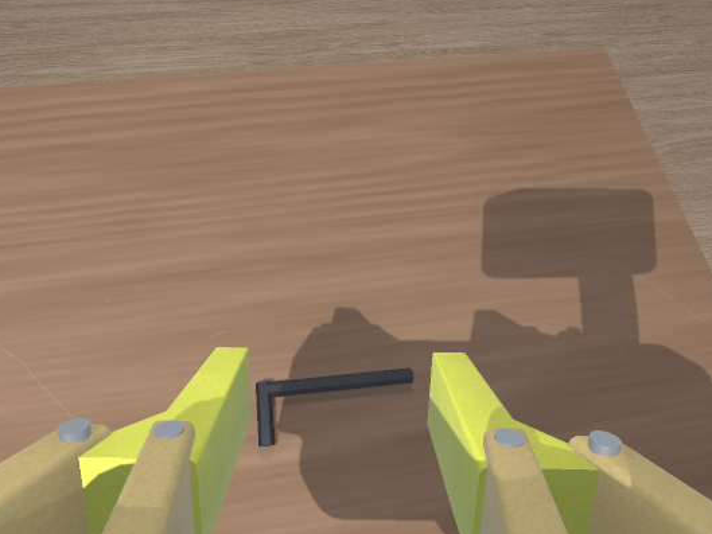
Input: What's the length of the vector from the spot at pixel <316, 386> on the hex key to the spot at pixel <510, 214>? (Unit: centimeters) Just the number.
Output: 12.5
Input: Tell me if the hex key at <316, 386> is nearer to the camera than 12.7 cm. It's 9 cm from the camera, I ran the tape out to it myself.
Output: yep
